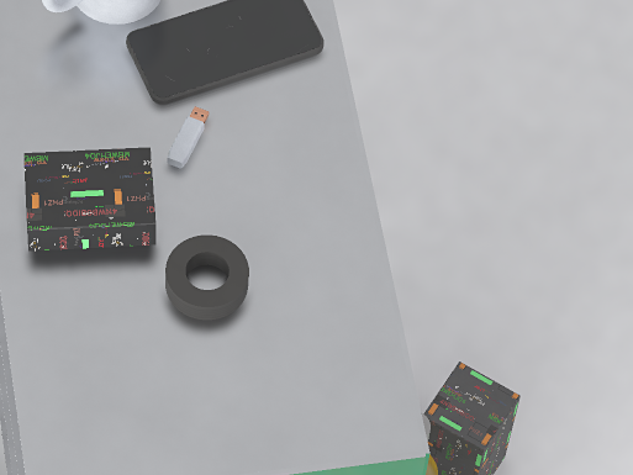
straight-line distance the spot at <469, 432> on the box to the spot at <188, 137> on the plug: 56 cm
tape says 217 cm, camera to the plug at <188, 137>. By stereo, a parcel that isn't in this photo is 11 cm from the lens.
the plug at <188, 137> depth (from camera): 217 cm
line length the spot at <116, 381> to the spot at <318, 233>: 19 cm
